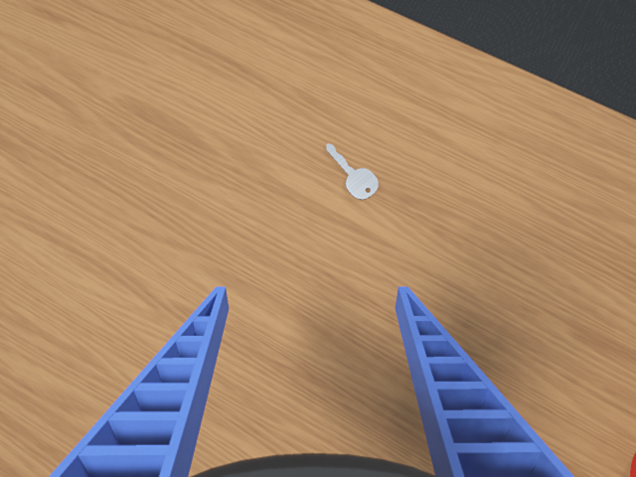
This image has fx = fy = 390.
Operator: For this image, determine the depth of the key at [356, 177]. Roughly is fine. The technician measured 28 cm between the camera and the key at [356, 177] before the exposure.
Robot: 28 cm
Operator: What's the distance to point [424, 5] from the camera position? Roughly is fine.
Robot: around 111 cm
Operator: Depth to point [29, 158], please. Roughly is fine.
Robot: around 30 cm
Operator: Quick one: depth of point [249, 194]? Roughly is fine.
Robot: around 28 cm
